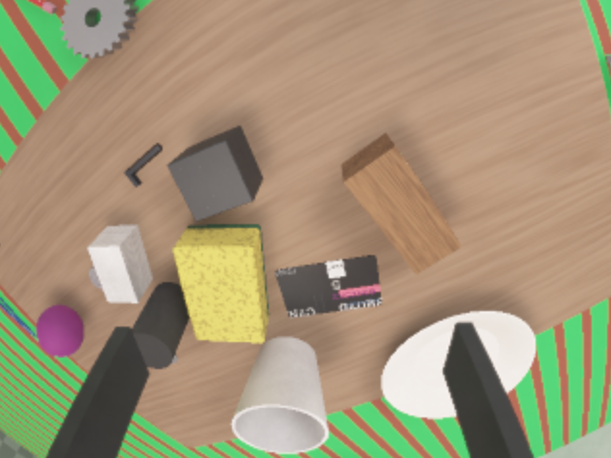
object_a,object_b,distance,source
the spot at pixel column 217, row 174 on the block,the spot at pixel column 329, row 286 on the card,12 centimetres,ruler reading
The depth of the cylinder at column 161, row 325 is 23 centimetres.
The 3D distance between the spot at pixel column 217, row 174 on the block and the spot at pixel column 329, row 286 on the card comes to 12 centimetres.
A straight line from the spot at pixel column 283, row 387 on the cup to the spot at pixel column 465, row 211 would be 17 centimetres long.
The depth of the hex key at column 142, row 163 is 22 centimetres.
